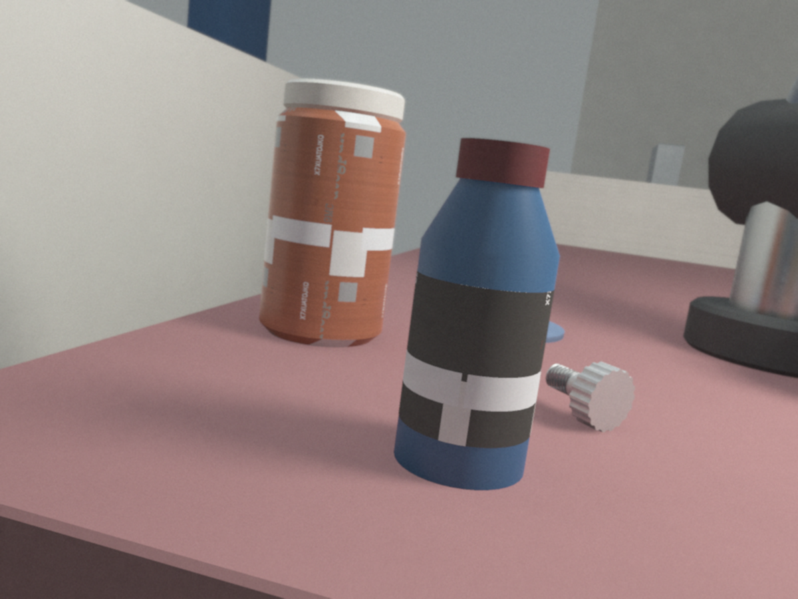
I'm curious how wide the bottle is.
I'd put it at 4.5 centimetres.
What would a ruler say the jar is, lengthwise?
Looks like 14.2 centimetres.
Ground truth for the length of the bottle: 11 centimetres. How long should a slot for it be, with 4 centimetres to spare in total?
That would be 15 centimetres.
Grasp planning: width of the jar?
6.9 centimetres
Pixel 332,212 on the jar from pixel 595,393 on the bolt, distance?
I get 15.9 centimetres.
